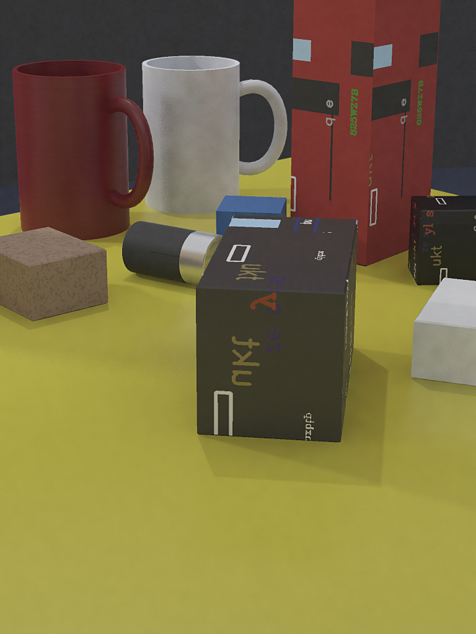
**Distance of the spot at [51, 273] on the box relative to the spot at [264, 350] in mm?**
203 mm

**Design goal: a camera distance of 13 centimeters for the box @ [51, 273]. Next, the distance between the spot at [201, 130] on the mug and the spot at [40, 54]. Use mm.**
2639 mm

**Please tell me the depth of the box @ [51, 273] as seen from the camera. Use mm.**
737 mm

